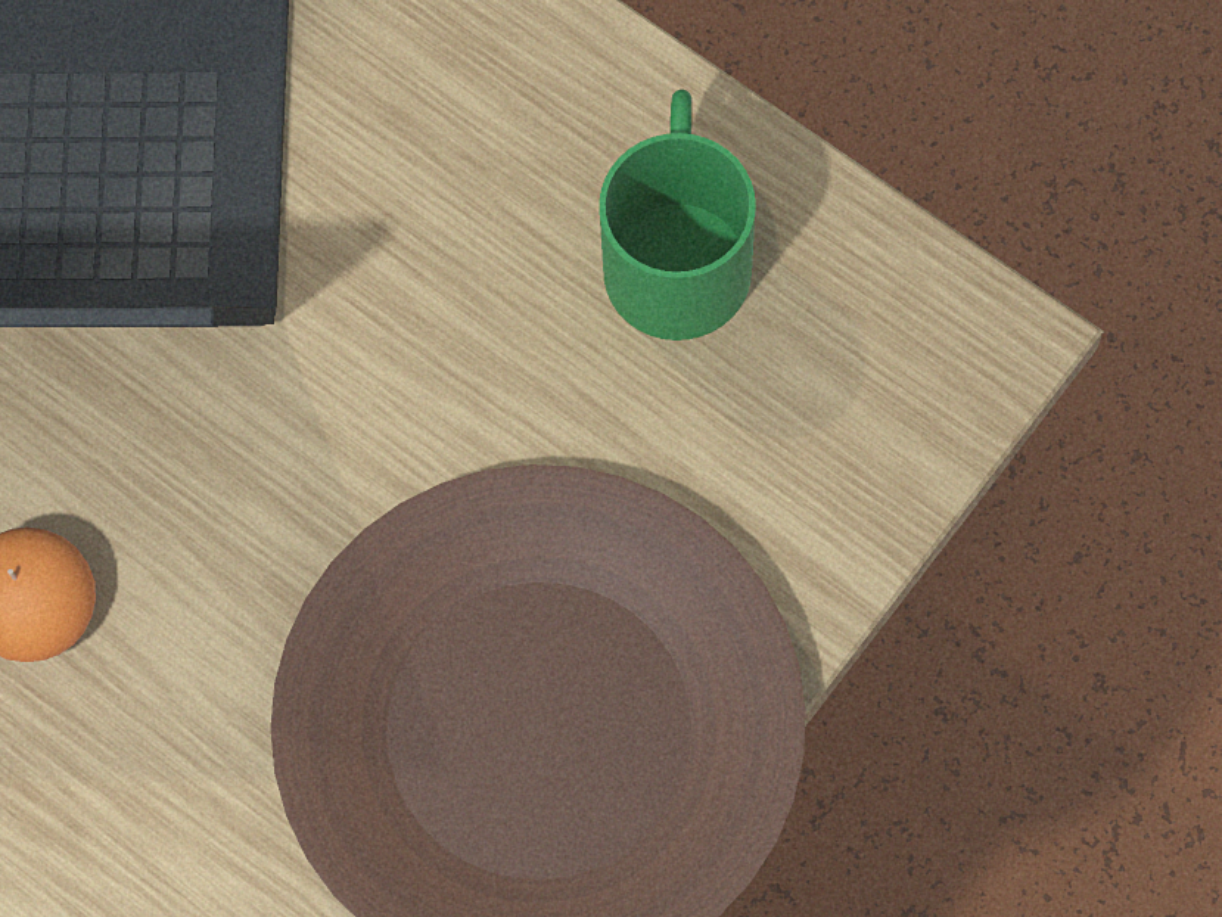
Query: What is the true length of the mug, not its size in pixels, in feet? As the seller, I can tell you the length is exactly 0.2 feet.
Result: 0.2 feet
